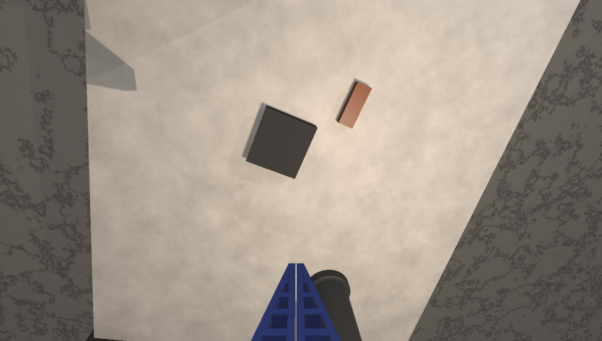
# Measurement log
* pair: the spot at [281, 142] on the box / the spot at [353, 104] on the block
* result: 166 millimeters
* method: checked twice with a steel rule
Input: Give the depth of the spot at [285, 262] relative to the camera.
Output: 693 millimeters.
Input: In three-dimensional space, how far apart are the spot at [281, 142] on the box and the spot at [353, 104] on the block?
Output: 166 millimeters.
